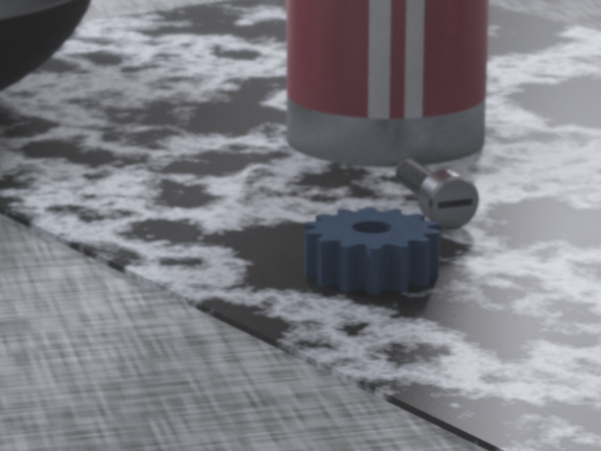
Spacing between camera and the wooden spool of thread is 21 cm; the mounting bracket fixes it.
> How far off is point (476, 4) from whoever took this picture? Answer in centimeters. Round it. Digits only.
64
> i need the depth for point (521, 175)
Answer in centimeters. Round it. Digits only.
64
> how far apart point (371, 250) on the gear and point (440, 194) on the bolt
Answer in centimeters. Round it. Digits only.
5
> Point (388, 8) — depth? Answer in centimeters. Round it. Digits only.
63
